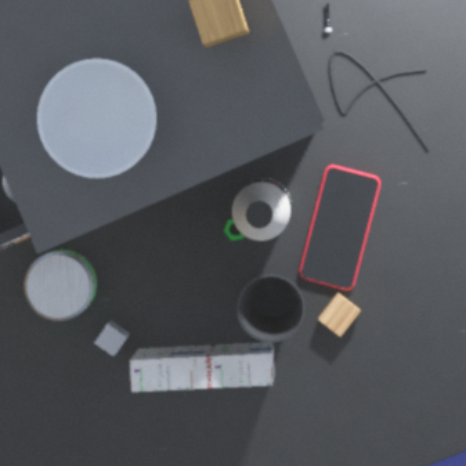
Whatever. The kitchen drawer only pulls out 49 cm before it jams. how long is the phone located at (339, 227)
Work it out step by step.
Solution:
Distance: about 165.3 cm
Edge pixels: (325, 284), (354, 172)
Size in pixels = sqrt((354 - 325)^2 + (284 - 172)^2) = 116 px
Focal length: about 1330 px
Physical size = distance * size in pixels / focal length = 165.3 * 116 / 1330 = 14.4 cm
